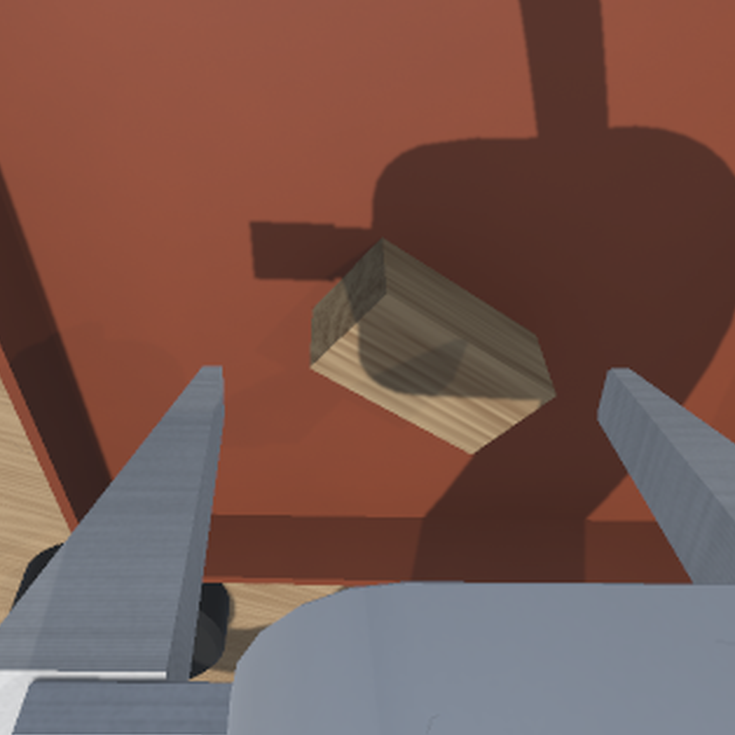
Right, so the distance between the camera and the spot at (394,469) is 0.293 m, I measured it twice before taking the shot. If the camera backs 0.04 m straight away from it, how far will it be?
It works out to 0.333 m.
